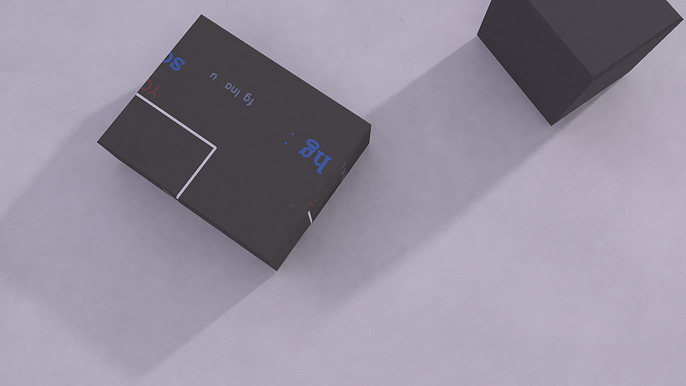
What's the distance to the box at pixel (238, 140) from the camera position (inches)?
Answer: The box at pixel (238, 140) sits about 10.1 inches away.
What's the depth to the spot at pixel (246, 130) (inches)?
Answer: I'd estimate 10.1 inches.
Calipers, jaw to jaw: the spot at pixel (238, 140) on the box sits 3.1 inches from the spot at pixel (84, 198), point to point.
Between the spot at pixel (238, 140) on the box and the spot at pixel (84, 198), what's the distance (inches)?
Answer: It comes to 3.1 inches.
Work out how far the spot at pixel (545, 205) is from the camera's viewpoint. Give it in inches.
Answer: Depth: 10.9 inches.
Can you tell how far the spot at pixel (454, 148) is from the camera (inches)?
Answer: That's 11.1 inches.
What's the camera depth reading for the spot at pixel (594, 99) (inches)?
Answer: 11.3 inches from the camera.
